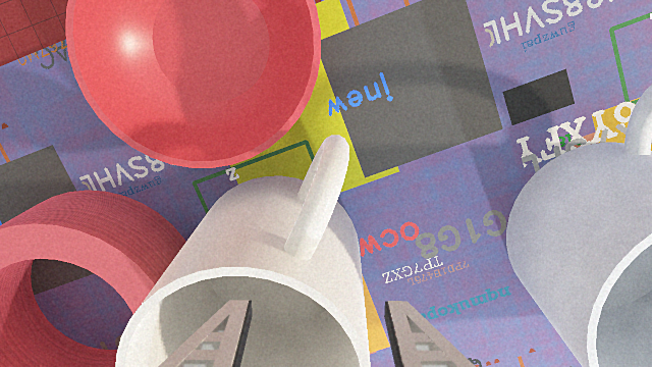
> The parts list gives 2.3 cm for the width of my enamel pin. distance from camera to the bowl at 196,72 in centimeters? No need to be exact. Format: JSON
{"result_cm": 24}
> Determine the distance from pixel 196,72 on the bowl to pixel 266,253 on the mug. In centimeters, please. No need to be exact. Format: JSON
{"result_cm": 11}
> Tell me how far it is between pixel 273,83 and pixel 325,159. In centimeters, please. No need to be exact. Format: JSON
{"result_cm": 7}
